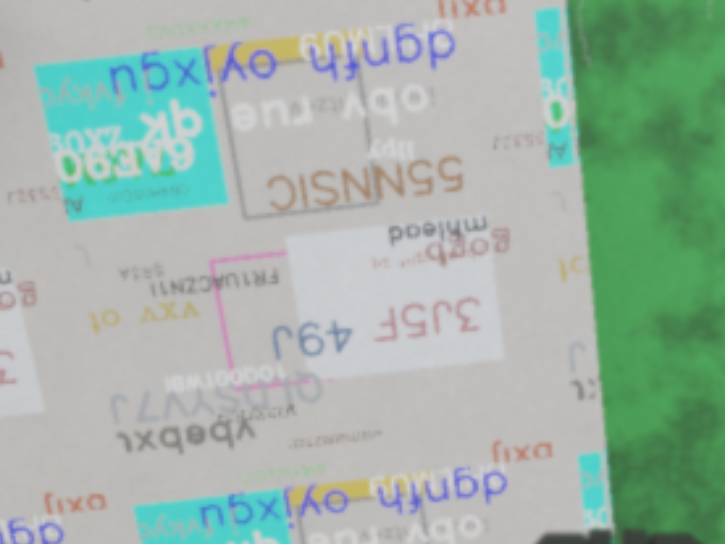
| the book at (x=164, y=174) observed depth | 188 mm |
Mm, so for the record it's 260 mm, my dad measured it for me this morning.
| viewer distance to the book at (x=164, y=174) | 260 mm |
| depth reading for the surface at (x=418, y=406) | 275 mm |
